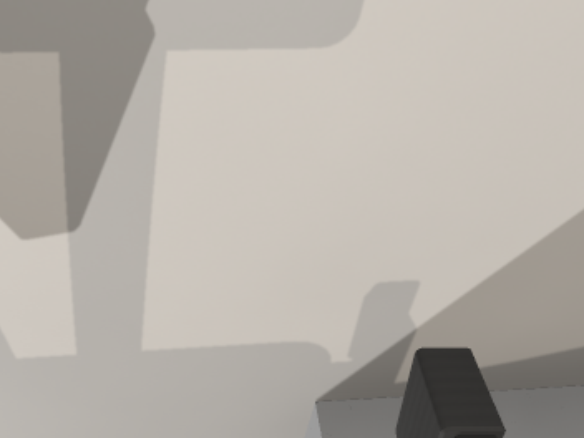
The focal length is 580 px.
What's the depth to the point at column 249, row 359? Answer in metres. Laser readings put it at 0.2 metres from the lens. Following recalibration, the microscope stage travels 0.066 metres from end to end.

0.2 metres

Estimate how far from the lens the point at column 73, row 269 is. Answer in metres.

0.153 metres

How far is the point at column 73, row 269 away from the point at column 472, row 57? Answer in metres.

0.111 metres

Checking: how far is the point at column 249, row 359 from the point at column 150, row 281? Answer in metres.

0.056 metres

